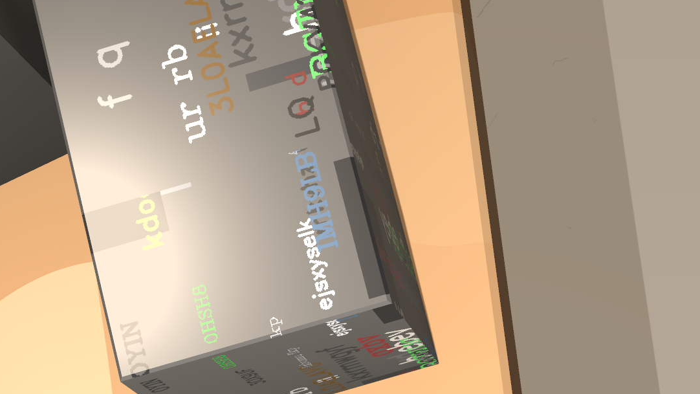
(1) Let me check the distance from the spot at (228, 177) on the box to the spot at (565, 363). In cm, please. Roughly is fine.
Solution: 102 cm
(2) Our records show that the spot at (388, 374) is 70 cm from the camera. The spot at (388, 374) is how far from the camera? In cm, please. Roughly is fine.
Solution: 70 cm
